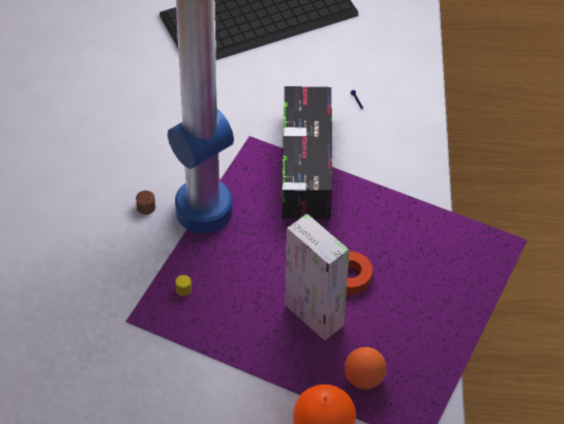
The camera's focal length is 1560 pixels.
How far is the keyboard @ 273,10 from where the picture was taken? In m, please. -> 2.55
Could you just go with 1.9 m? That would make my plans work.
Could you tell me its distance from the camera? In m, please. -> 2.55
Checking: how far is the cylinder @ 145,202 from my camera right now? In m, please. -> 2.29
